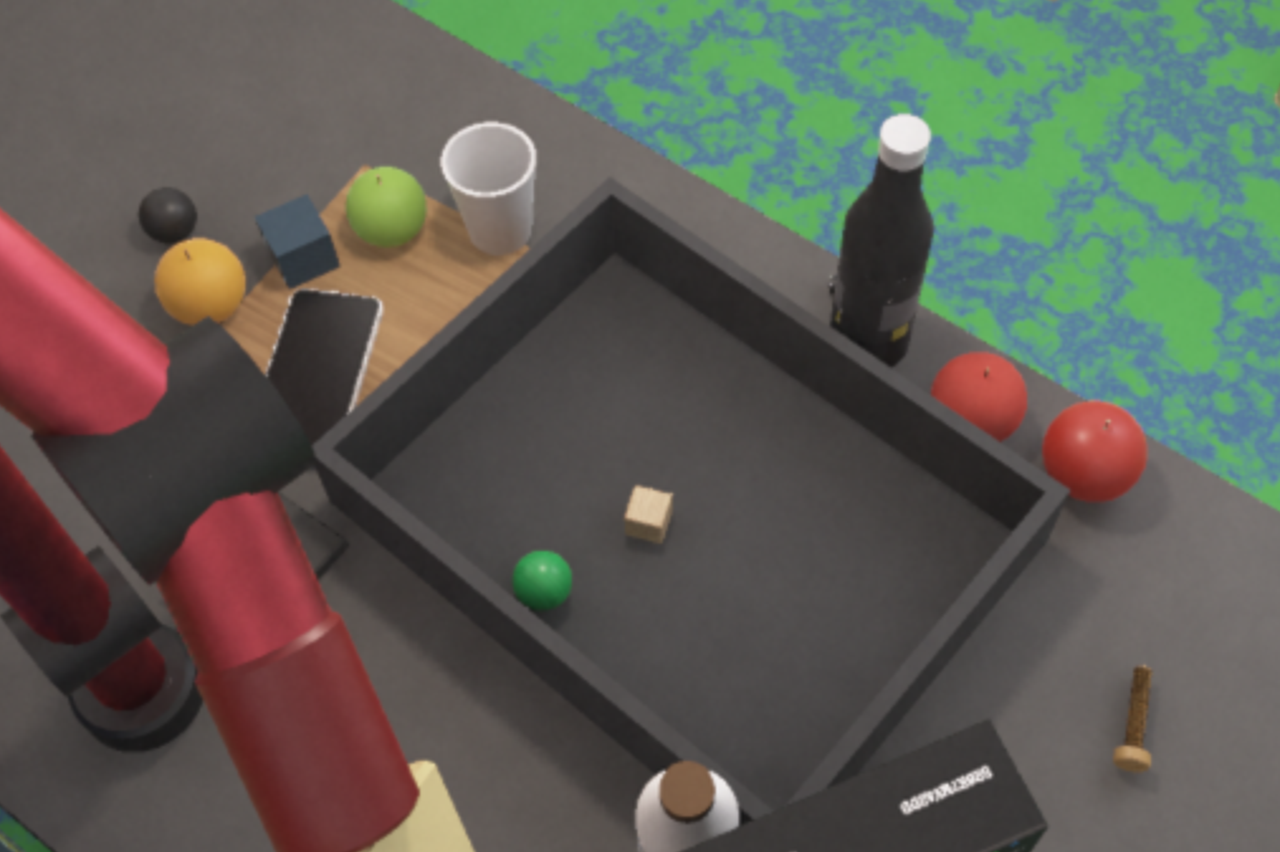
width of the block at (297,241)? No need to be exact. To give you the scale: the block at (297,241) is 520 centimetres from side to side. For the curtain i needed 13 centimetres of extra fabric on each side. That 520 centimetres doesn't fit this picture. I'd estimate 4 centimetres.
